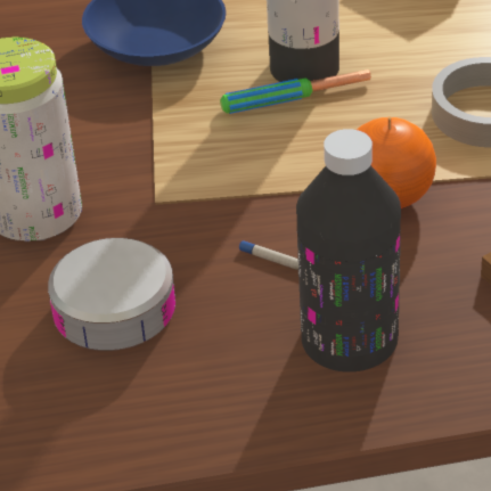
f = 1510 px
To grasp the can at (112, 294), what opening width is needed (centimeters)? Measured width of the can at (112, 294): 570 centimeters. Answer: It looks closer to 8.3 centimeters, so I'd double-check that 570 centimeters.
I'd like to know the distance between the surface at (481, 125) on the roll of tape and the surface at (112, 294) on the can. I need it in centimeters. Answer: 33.5 centimeters
